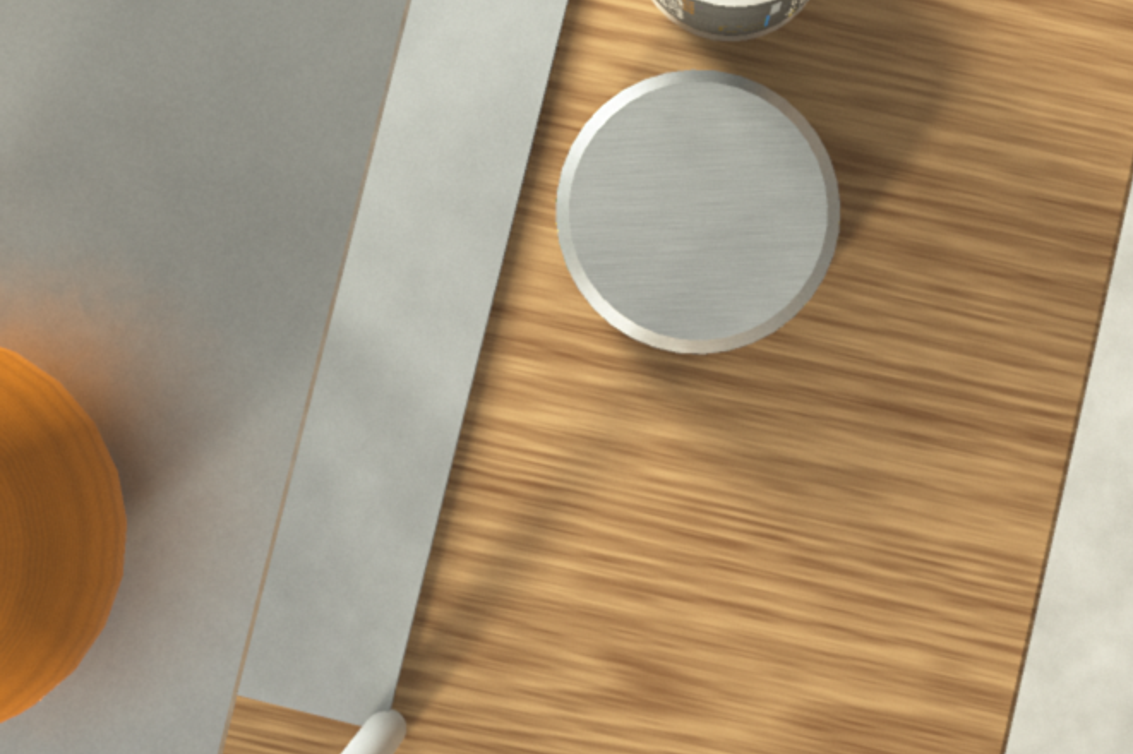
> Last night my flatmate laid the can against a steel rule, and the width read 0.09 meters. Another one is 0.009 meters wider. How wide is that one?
0.099 meters
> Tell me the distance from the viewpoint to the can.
about 0.729 meters
